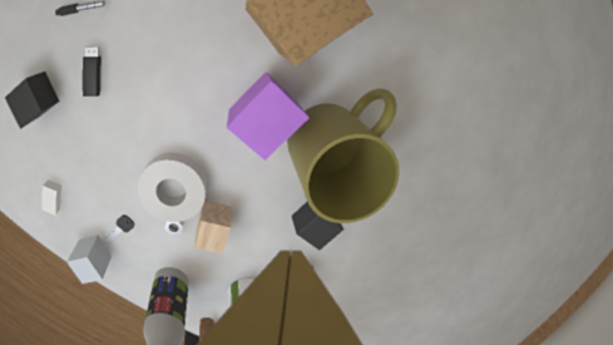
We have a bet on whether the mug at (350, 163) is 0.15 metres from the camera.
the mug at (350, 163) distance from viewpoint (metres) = 0.334
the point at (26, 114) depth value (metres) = 0.21
